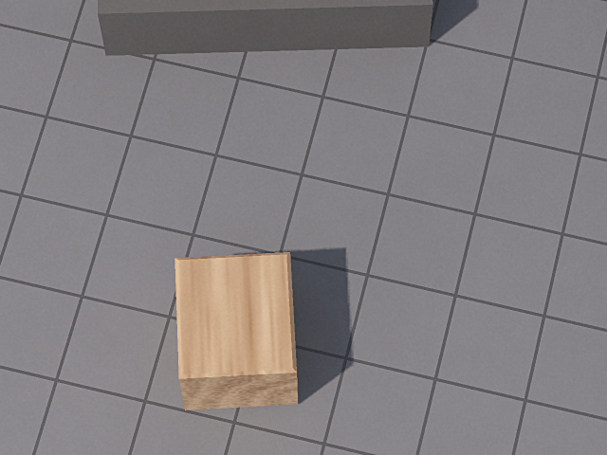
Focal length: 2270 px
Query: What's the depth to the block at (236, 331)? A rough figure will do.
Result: About 64 centimeters
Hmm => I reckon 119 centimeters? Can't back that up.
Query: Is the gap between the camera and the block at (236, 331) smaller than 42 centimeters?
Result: Nope
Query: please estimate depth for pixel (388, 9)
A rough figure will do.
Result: About 68 centimeters
